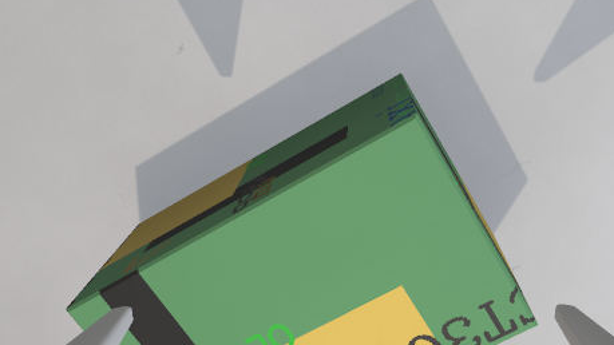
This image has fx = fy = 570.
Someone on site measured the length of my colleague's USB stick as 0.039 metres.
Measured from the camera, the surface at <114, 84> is 0.176 metres away.
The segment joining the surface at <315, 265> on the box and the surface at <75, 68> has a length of 0.097 metres.
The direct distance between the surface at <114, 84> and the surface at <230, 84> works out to 0.035 metres.
